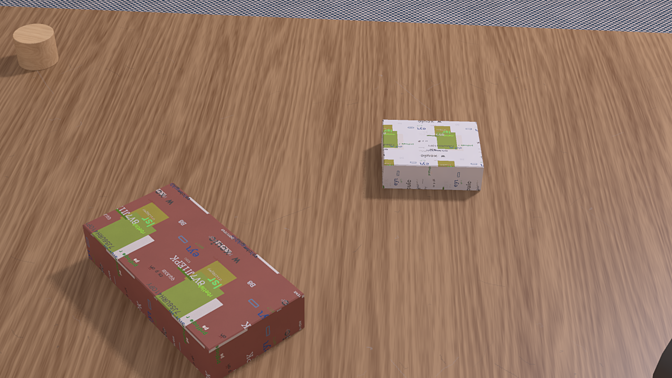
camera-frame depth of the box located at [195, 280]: 744 millimeters
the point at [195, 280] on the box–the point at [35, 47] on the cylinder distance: 413 millimeters
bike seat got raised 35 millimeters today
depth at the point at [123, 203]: 873 millimeters
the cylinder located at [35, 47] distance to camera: 1027 millimeters
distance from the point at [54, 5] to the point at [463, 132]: 2257 millimeters
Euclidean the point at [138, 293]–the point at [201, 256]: 56 millimeters
